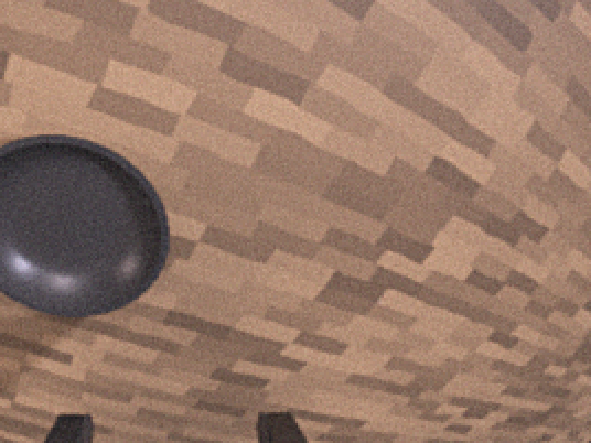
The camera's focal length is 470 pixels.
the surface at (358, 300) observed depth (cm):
22.7
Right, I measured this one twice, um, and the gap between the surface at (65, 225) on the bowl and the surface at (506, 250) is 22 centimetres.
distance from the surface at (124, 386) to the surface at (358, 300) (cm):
13.4
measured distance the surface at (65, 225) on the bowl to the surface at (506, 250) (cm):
22
